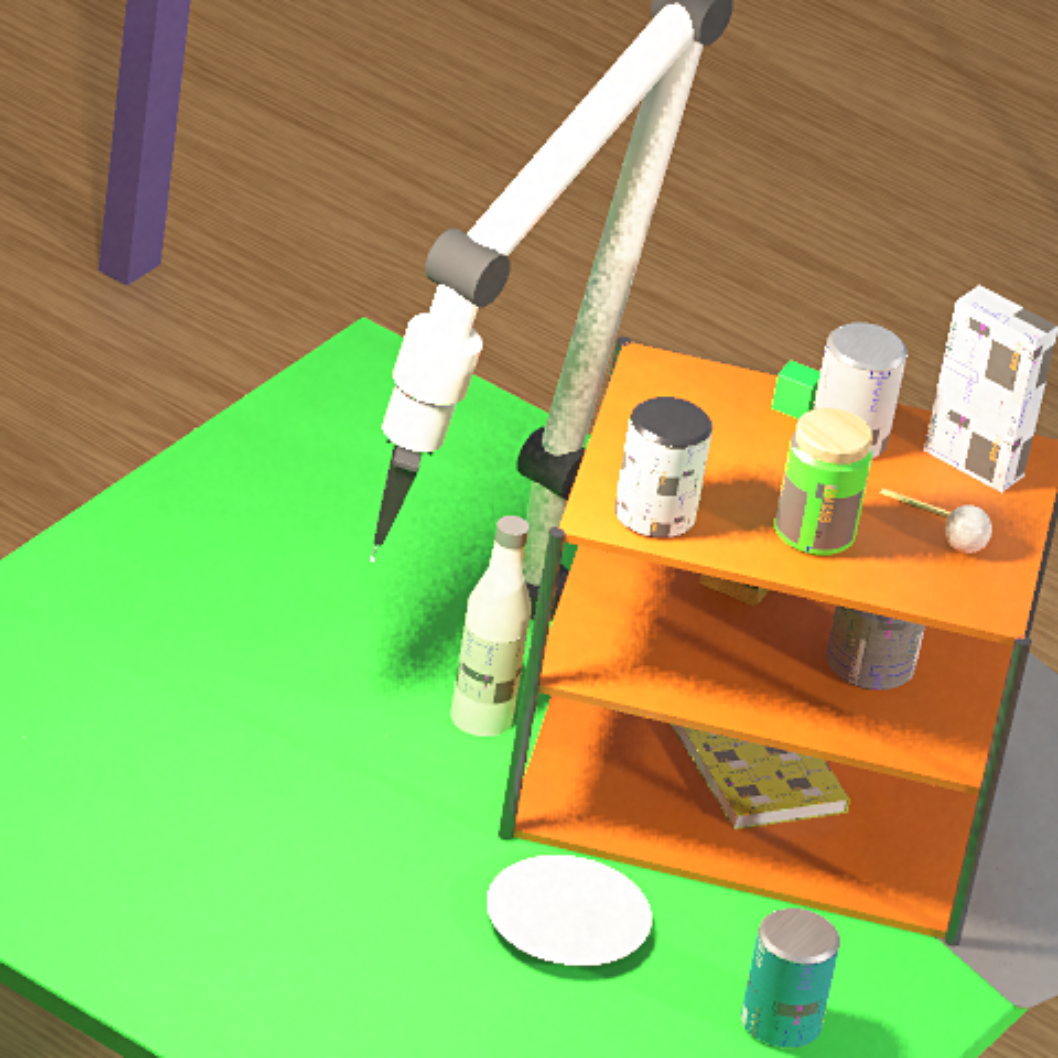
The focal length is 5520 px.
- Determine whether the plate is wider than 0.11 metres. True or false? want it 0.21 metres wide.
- True
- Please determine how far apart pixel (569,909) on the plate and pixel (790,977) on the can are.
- Around 0.26 metres
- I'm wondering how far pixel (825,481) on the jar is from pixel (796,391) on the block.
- Around 0.23 metres
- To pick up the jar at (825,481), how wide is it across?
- Around 0.07 metres
